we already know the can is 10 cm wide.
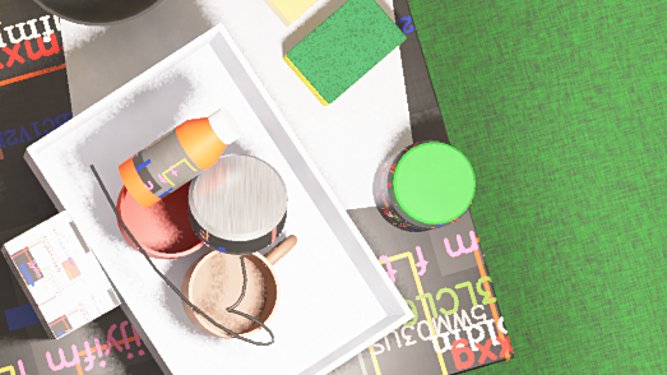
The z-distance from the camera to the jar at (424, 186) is 314 cm.
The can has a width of 10 cm.
